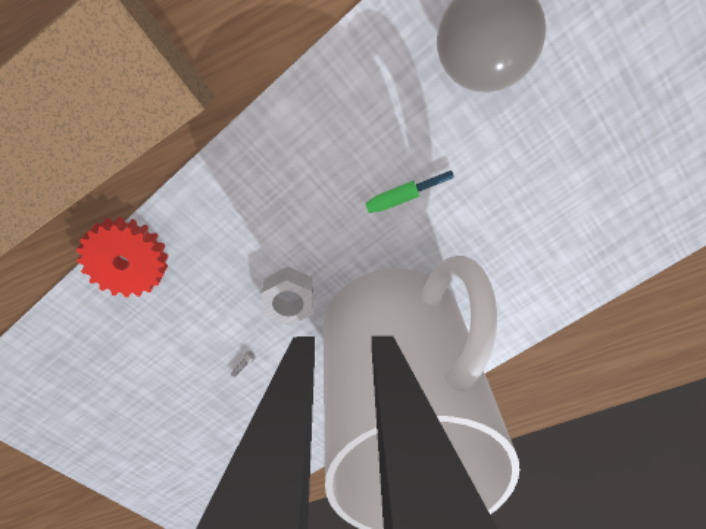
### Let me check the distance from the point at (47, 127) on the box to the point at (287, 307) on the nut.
138 mm

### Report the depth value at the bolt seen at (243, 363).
294 mm

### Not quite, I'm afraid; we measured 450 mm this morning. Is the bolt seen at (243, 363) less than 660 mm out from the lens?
yep

